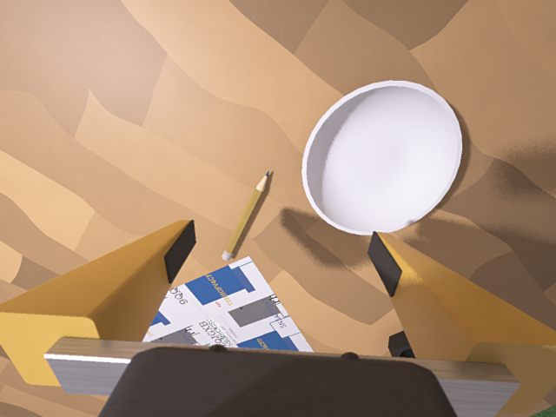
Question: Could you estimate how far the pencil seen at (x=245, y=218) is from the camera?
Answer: About 8.2 inches.

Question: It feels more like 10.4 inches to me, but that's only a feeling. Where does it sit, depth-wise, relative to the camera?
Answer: About 8.2 inches.

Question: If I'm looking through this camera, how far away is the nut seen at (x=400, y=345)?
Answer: About 10.3 inches.

